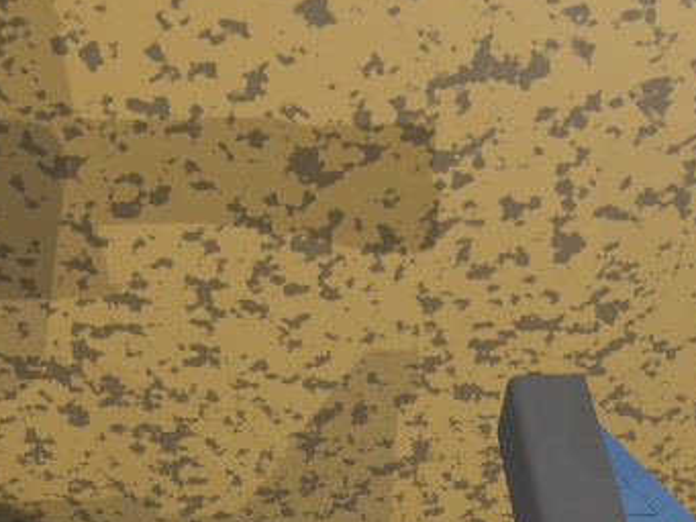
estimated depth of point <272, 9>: 10.7 centimetres.
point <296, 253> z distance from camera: 13.1 centimetres.
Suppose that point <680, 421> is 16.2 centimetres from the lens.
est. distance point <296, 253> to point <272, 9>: 3.7 centimetres.
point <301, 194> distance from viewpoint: 12.5 centimetres.
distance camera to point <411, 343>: 14.5 centimetres.
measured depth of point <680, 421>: 16.2 centimetres.
